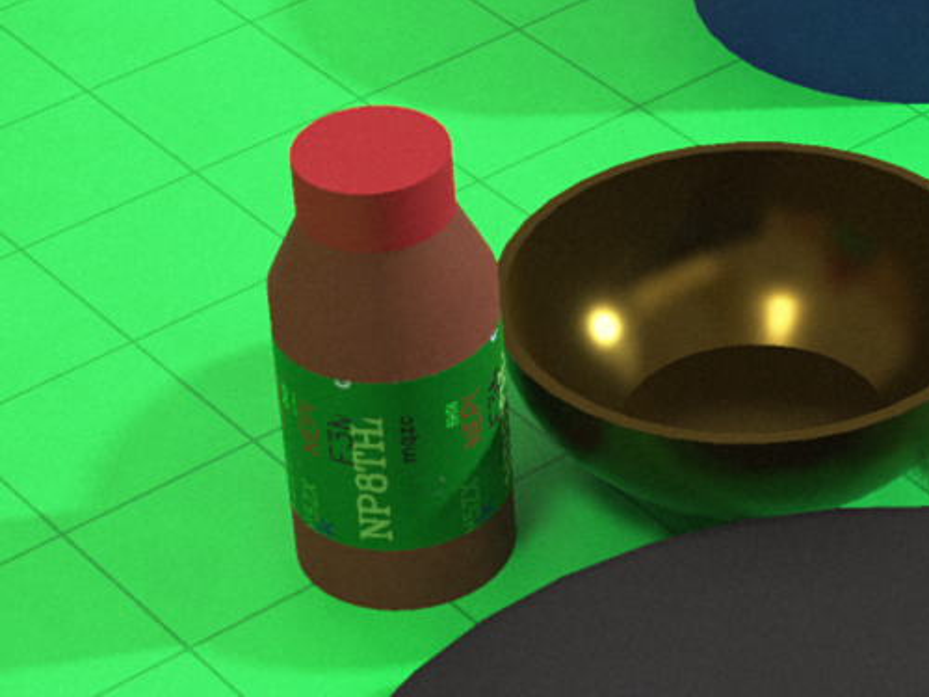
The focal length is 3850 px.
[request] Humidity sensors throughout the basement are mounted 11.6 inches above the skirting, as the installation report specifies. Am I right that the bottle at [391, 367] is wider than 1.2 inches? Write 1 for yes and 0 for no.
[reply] 1
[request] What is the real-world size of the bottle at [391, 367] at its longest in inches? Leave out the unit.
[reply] 3.9
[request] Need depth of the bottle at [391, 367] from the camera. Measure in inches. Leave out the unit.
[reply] 27.9
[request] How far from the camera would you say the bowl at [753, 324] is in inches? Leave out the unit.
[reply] 31.6
